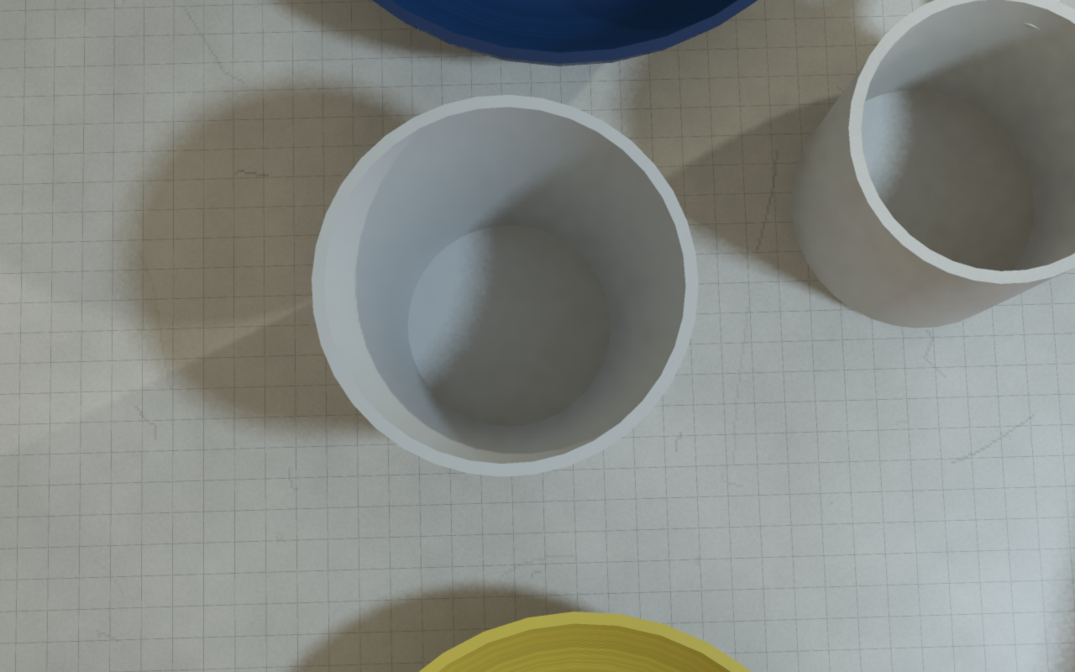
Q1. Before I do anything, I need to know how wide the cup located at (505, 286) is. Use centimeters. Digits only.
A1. 9

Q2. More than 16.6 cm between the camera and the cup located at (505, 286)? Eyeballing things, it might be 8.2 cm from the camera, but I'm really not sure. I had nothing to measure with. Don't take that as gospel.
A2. Yes.

